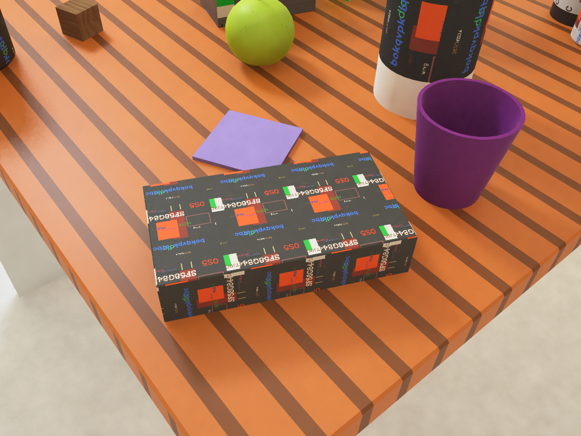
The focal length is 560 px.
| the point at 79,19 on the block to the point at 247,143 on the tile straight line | 0.253 m |
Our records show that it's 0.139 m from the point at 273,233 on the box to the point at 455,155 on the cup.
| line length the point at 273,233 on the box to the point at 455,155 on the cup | 0.139 m |
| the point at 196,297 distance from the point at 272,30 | 0.294 m |
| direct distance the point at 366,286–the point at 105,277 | 0.176 m |
